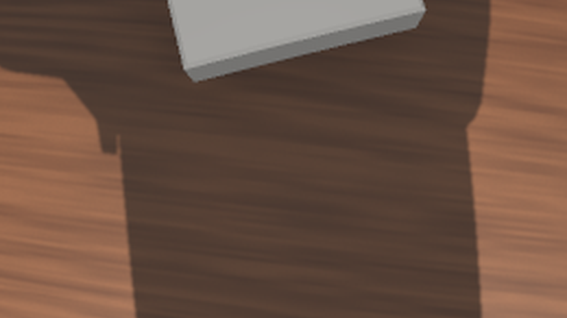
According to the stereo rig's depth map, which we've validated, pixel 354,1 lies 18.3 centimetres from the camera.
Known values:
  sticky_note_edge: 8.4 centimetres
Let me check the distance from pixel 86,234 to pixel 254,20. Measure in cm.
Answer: 7.7
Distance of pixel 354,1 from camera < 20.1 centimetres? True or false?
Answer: true
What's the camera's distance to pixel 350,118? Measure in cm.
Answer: 20.1
